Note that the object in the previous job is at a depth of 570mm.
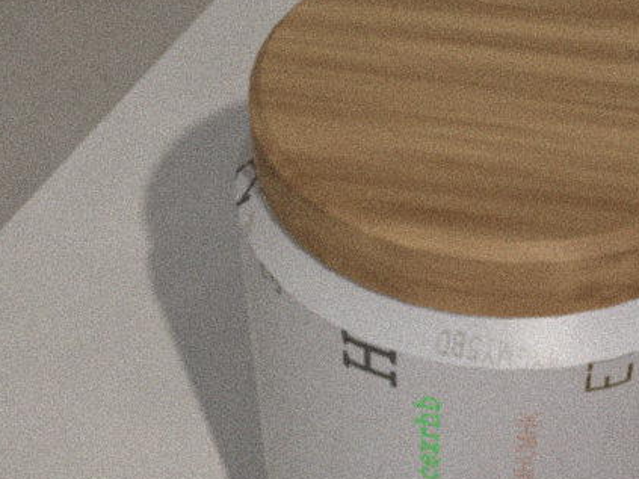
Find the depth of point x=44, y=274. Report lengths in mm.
402mm
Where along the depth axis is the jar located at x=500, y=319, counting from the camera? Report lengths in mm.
214mm
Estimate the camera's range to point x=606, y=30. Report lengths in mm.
240mm
